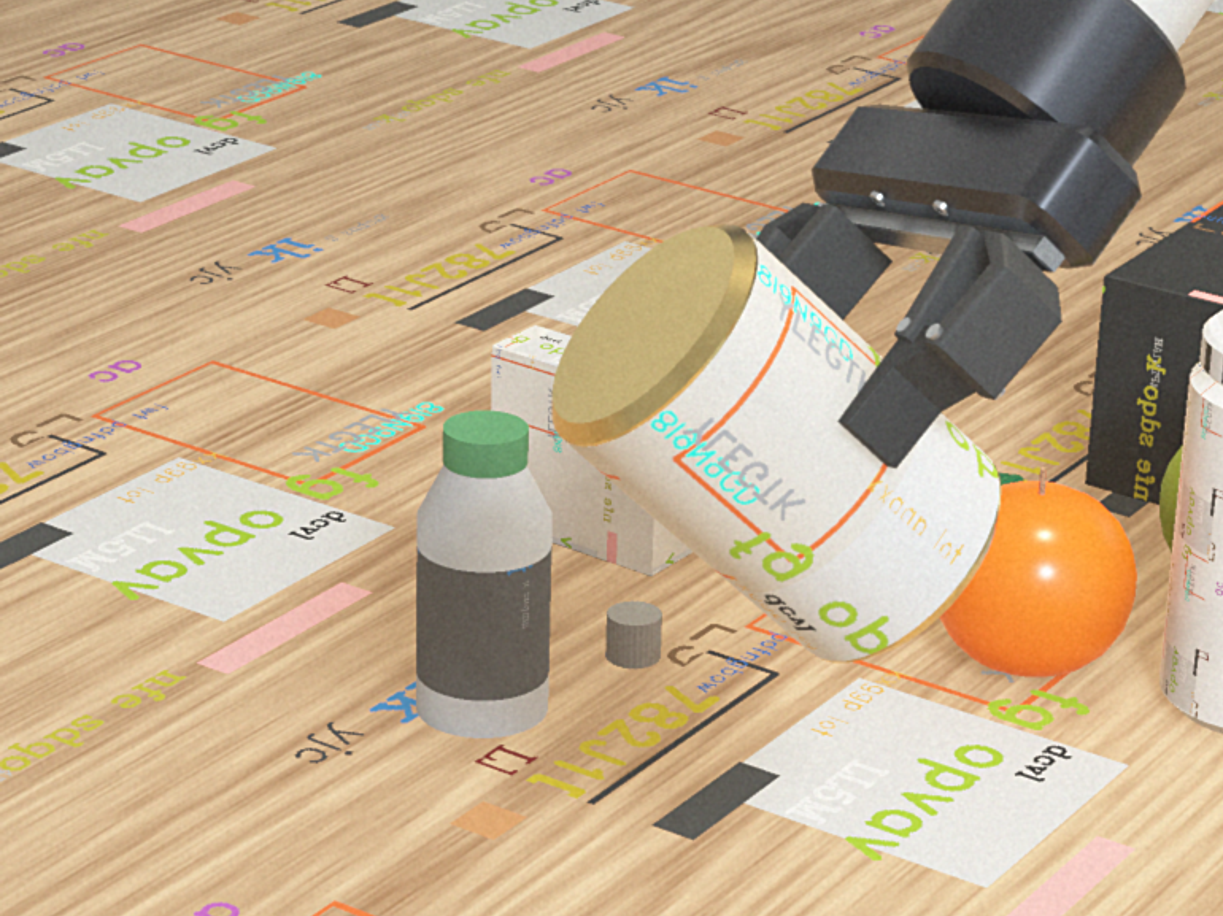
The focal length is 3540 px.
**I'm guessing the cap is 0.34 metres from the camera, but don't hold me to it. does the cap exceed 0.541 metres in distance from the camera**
yes

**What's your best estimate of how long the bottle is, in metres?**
0.117

